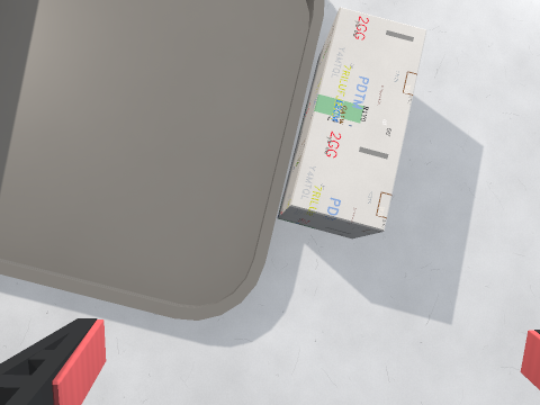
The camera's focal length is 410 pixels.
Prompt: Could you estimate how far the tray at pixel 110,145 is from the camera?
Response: About 27 cm.

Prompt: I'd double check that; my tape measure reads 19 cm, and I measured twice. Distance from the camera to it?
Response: 19 cm.

